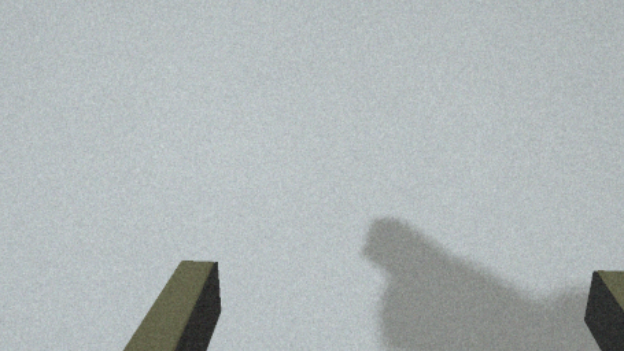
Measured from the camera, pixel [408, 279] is 21.3 cm away.
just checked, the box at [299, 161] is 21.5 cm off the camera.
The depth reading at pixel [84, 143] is 20.7 cm.
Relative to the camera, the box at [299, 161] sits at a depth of 21.5 cm.
